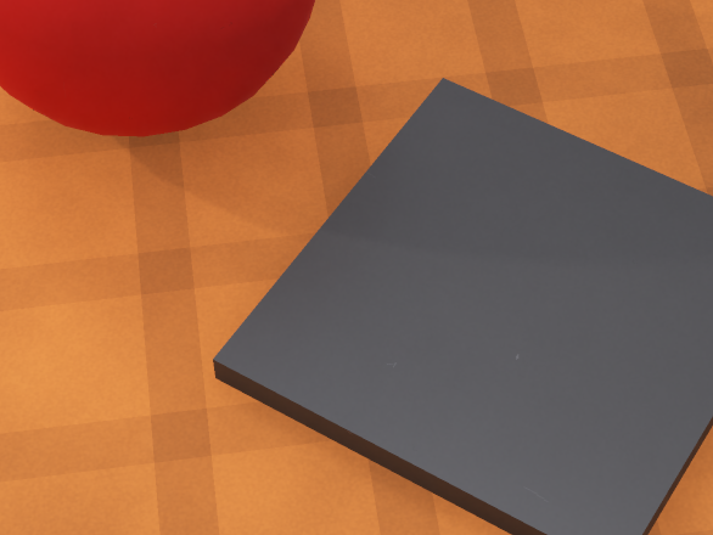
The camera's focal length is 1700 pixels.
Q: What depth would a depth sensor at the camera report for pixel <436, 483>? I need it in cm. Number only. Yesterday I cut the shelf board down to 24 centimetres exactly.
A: 29.4
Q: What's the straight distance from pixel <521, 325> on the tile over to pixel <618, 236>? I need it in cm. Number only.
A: 2.9
